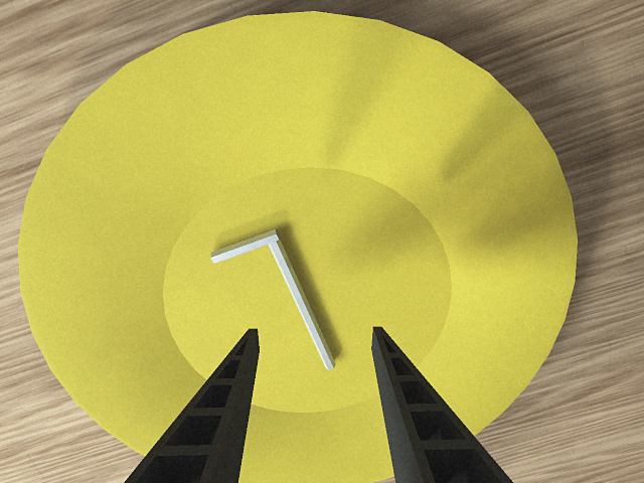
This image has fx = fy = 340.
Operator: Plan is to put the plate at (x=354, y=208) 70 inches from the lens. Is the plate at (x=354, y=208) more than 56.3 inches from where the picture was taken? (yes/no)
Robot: no
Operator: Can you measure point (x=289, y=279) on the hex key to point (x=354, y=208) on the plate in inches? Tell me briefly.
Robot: Estimated: 1.7 inches.
